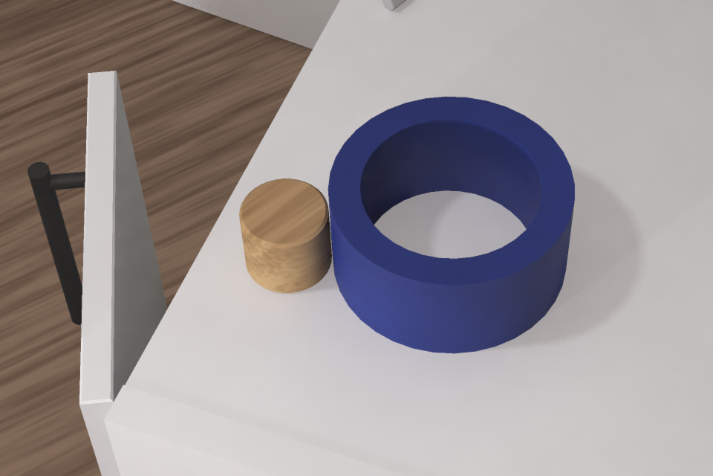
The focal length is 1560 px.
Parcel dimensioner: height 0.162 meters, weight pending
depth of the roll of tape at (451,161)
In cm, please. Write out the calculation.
Actual span ≈ 9.8 cm
Opposite edges: (330, 224), (571, 224)
Span in pixels = 571 - 330 = 241 px
Depth = focal length * actual span / span in pixels = 1560 * 9.8 / 241 = 63.4 cm
